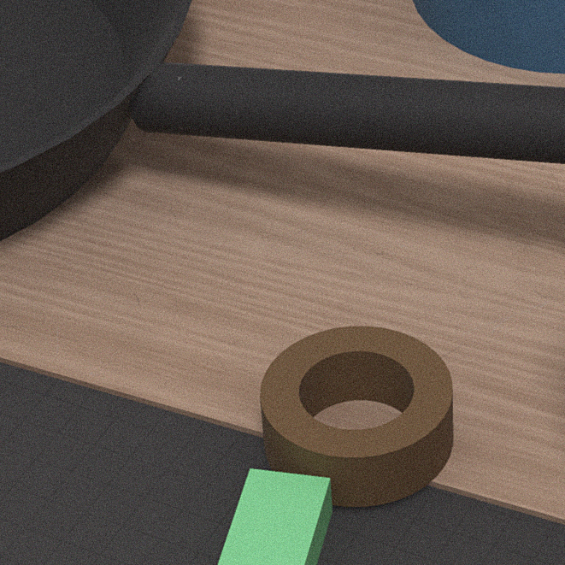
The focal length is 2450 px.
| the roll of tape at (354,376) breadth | 52 millimeters |
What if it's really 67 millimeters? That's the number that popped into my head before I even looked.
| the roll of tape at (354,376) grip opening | 52 millimeters |
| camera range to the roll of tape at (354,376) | 696 millimeters |
